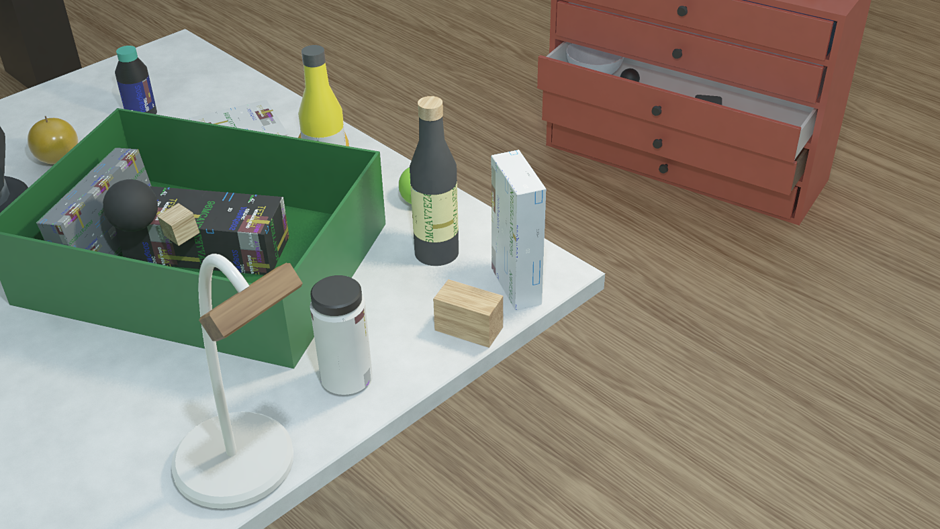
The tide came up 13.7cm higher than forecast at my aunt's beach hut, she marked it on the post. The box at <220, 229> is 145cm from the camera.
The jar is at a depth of 123.9cm.
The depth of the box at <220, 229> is 145cm.
